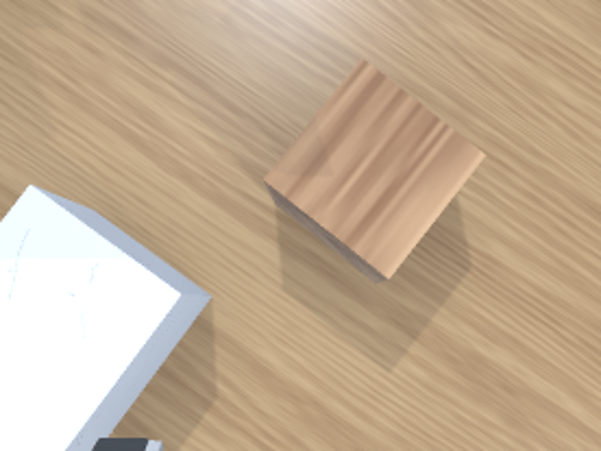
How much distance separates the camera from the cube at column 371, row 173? 19.1 cm
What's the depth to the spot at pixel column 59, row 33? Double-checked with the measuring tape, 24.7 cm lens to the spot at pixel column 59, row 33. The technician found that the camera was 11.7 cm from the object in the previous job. 24.7 cm
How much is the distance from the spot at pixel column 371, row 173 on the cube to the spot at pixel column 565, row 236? 8.7 cm
